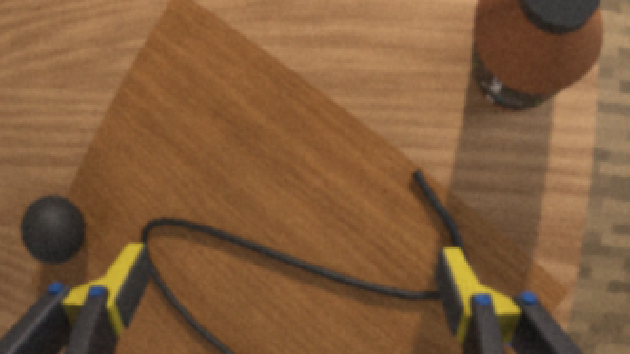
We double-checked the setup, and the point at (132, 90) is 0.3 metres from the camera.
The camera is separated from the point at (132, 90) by 0.3 metres.
